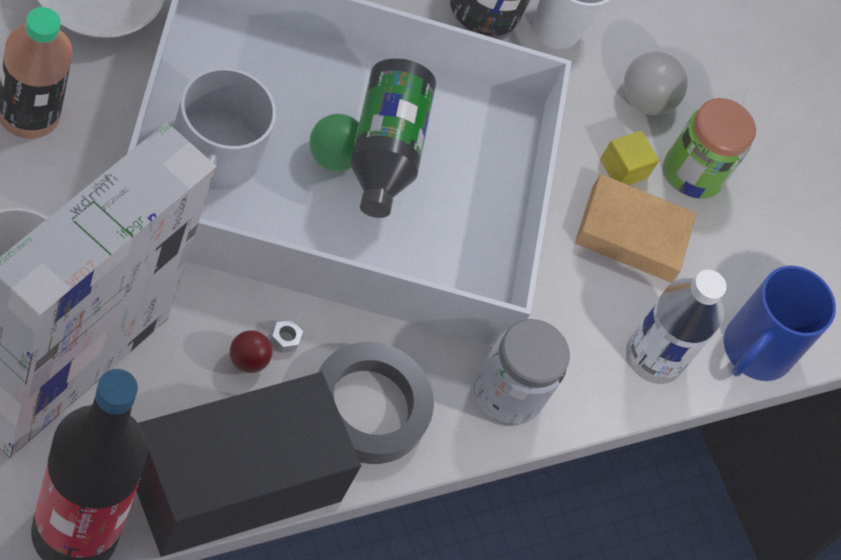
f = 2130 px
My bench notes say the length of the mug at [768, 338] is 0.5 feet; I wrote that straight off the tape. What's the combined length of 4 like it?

2 feet

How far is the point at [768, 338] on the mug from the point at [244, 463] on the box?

2 feet

